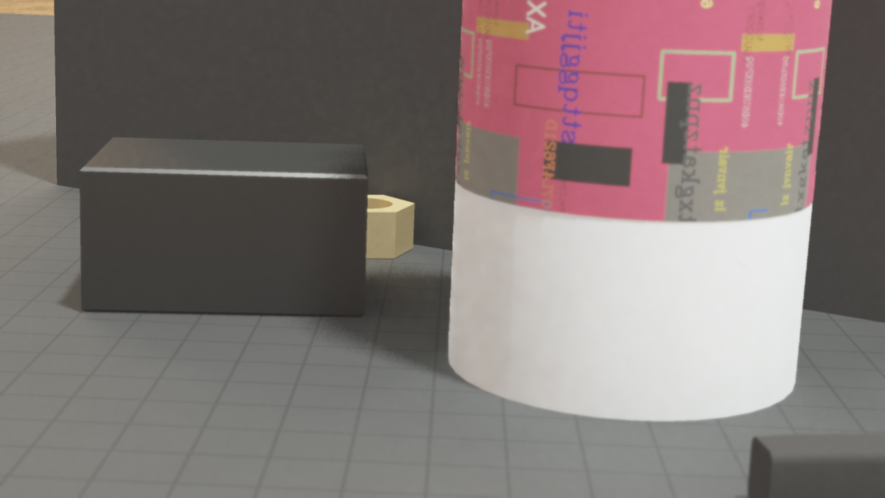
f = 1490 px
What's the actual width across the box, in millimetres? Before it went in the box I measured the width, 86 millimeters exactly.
86 millimeters wide.
